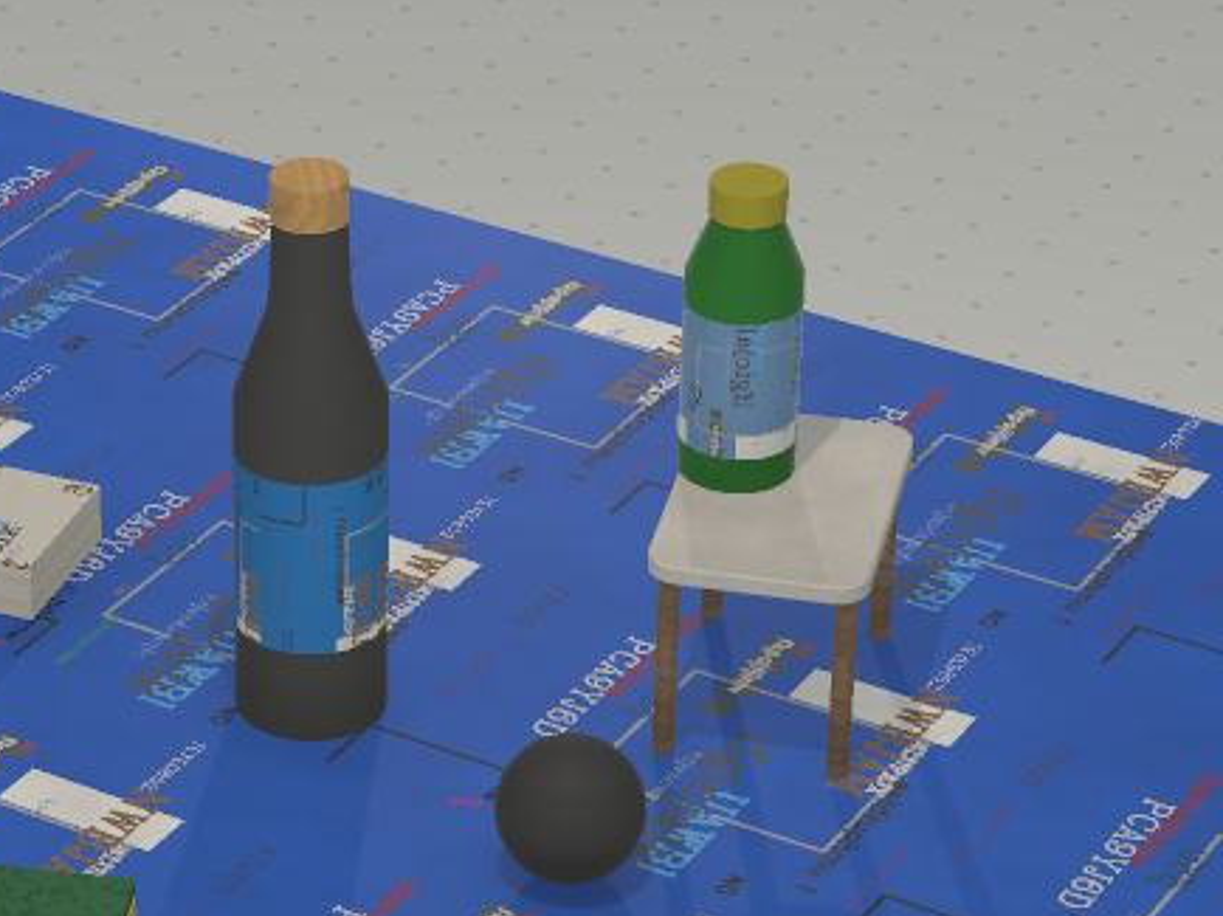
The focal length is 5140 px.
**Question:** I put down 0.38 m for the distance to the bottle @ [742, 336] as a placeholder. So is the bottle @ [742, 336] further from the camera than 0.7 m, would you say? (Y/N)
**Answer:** Y

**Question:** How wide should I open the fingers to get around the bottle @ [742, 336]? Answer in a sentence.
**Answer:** The true width of the bottle @ [742, 336] is 0.05 m.

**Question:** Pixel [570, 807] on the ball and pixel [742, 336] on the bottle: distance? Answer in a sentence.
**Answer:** Measured point to point, pixel [570, 807] on the ball and pixel [742, 336] on the bottle are 0.2 m apart.

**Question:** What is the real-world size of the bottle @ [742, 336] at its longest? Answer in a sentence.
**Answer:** The longest visible dimension of the bottle @ [742, 336] is 0.13 m.

